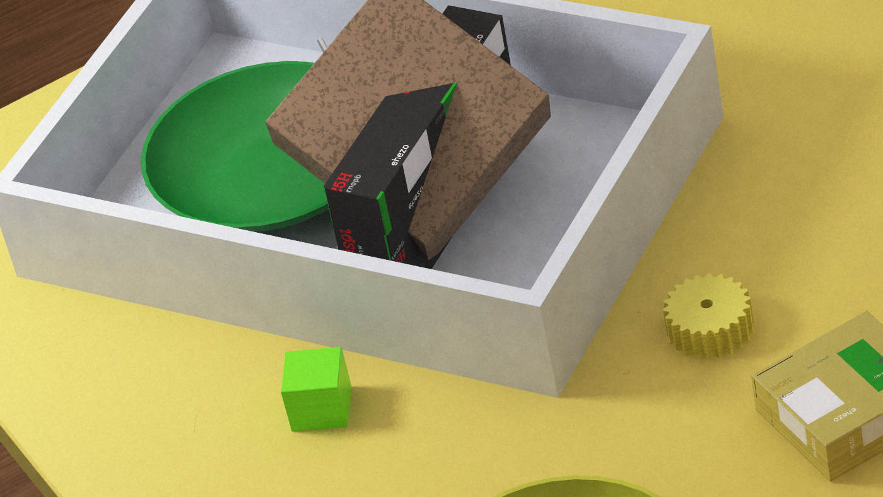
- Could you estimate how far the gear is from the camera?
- That's 200 centimetres.
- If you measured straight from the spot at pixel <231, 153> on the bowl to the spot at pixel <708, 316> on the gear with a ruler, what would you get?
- I'd say 37 centimetres.
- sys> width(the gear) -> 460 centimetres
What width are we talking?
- I think there's been a mix-up: it looks like 5 centimetres, not 460 centimetres.
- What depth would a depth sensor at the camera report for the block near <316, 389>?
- I'd say 199 centimetres.
